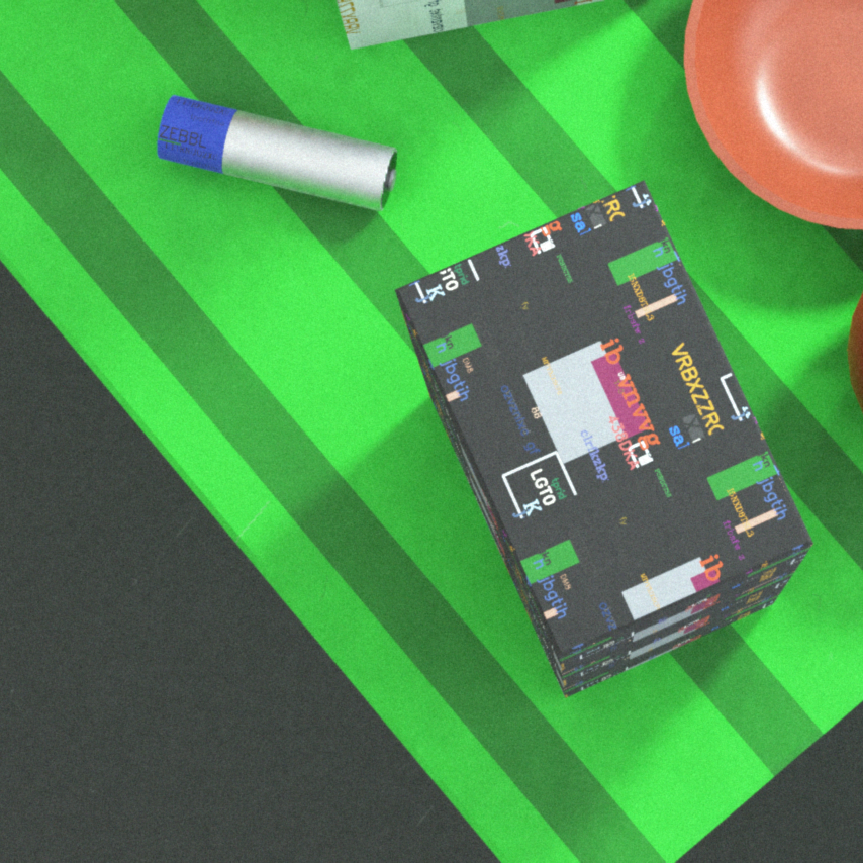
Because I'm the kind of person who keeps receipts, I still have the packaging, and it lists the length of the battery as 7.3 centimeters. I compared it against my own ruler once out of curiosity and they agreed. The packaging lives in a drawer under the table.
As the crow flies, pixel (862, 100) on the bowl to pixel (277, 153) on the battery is 18 centimeters.
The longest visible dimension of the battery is 7.3 centimeters.
